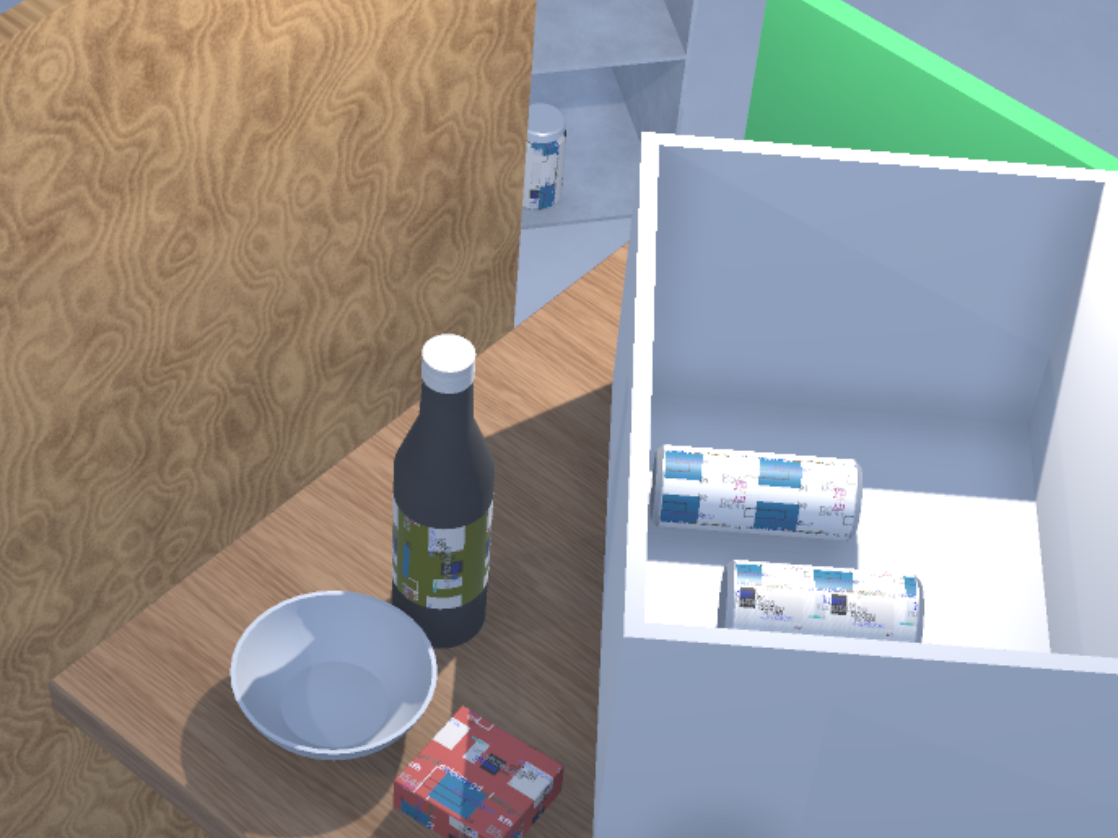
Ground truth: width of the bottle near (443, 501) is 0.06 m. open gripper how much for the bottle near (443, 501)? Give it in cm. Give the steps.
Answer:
Real span ~ 6.0 cm (given)
Answer: 6.0 cm
